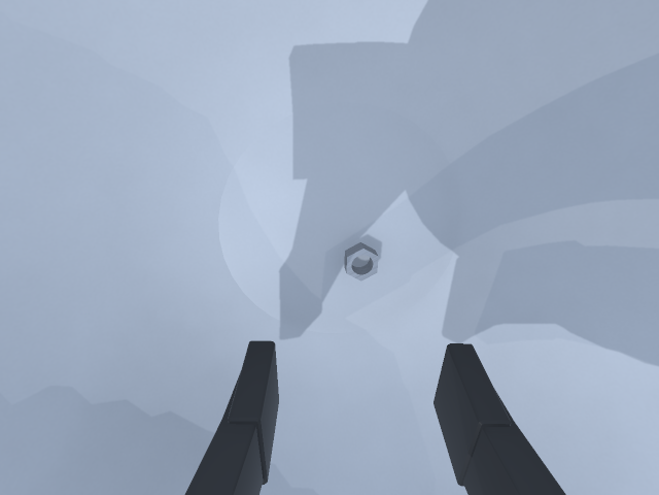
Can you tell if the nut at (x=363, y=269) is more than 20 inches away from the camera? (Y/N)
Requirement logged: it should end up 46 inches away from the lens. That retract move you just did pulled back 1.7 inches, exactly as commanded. N
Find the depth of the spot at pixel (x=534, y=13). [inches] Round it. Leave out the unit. 3
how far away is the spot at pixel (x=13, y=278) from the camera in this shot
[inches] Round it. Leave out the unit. 3
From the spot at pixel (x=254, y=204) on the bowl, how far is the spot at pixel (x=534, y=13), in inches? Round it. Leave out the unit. 3
